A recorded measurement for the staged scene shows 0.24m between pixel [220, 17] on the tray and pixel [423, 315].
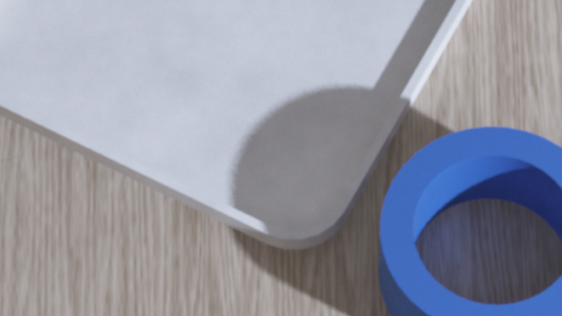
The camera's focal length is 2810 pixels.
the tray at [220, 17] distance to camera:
1.63m.
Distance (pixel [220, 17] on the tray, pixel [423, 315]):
0.24m.
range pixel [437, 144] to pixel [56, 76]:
0.23m.
